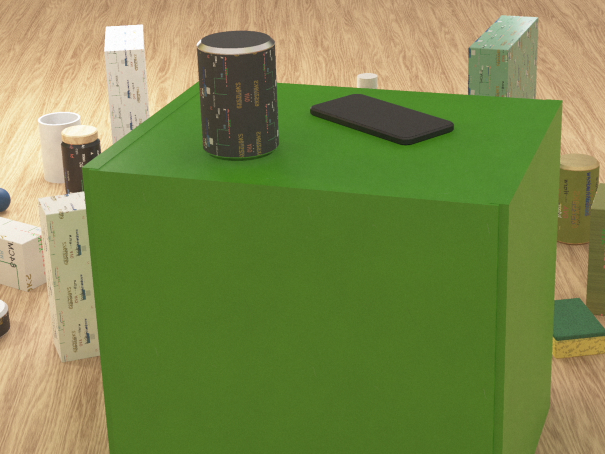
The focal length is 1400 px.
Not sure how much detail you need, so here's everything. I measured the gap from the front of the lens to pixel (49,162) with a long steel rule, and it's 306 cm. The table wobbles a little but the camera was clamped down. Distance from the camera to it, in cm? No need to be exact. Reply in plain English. 306 cm.
